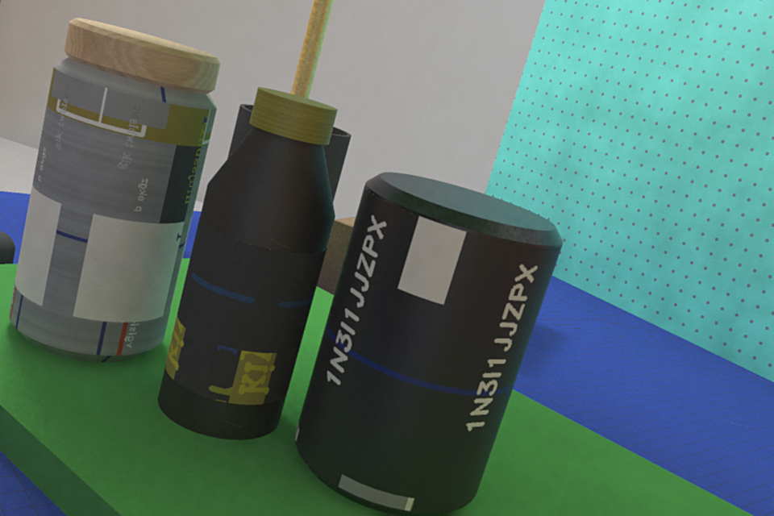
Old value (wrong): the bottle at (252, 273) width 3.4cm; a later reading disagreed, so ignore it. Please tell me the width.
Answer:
4.7cm
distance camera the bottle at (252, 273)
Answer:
28.1cm
